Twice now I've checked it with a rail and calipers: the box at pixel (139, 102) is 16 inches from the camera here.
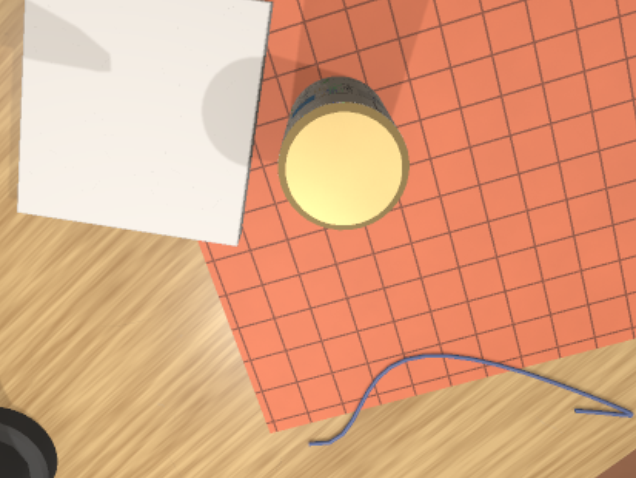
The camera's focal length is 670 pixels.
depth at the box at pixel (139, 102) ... 16 inches
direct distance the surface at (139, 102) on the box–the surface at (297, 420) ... 10.3 inches
